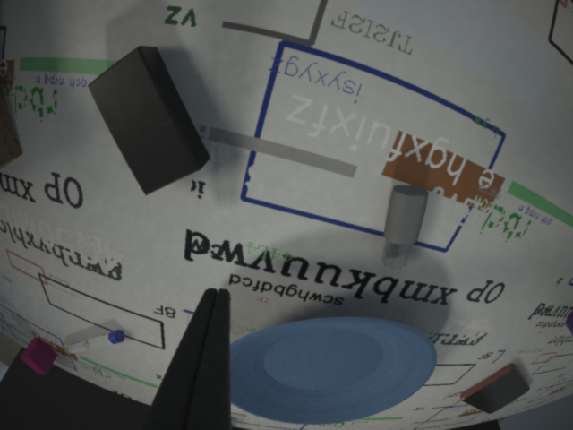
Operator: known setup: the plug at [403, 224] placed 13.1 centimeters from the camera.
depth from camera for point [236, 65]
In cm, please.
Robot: 11.1
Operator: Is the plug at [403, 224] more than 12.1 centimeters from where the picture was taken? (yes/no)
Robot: Yes.
